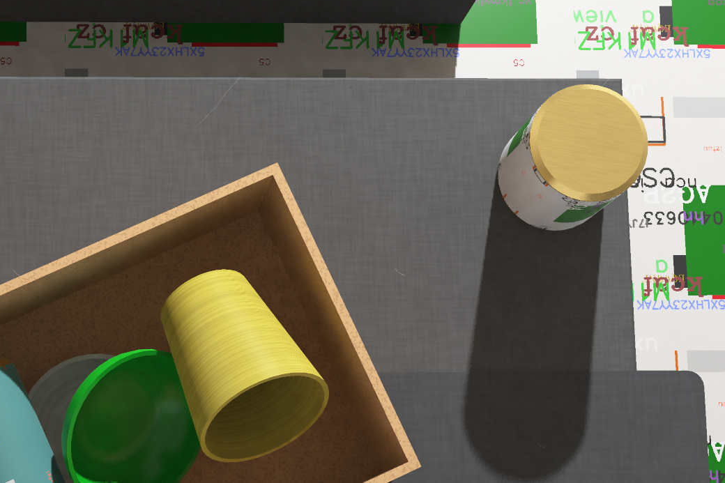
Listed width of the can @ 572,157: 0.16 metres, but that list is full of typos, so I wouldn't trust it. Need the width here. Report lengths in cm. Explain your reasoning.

Depth ≈ 124.0 cm
Edges: (531, 117), (613, 199)
Size in pixels = √((613 − 531)² + (199 − 117)²) = 116 px
Focal length ≈ 2020 px
Physical size = depth × size in pixels / focal length = 124.0 × 116 / 2020 = 7.1 cm
